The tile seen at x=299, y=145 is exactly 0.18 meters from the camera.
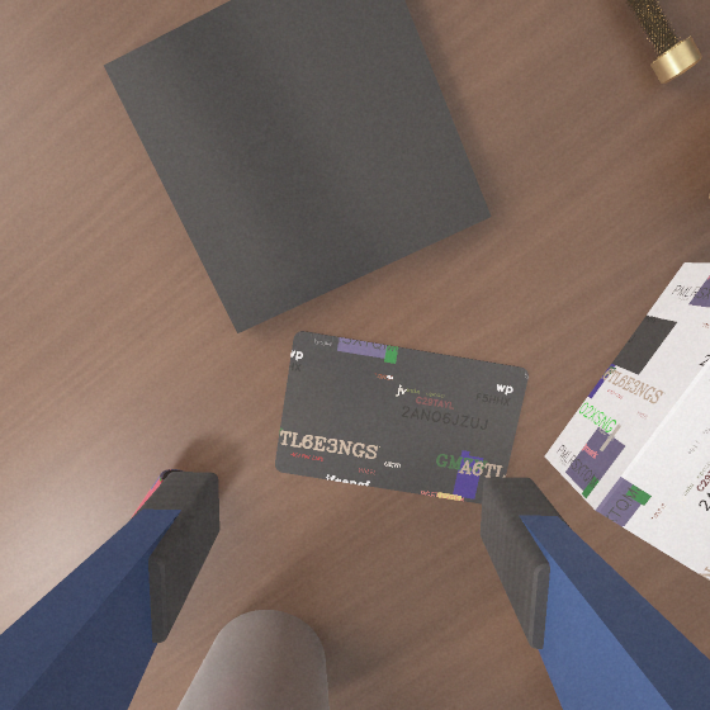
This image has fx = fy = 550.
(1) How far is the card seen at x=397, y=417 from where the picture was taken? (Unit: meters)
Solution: 0.2 meters.
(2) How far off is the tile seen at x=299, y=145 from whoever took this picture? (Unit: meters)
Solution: 0.18 meters.
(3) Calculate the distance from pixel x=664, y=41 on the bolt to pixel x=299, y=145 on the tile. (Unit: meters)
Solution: 0.12 meters.
